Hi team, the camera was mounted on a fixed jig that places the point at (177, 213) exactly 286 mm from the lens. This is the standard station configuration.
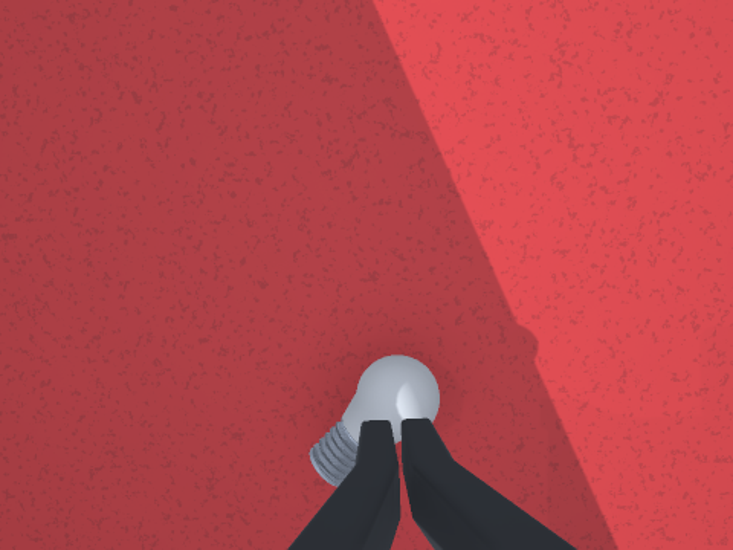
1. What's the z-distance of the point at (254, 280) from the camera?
290 mm
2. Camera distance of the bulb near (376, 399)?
257 mm
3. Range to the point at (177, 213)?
286 mm
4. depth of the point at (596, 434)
297 mm
